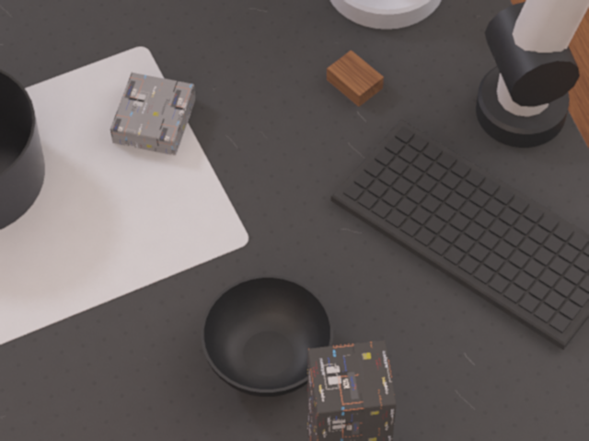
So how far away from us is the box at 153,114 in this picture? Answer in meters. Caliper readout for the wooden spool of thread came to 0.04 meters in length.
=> 1.81 meters
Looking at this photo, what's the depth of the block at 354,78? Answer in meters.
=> 1.85 meters
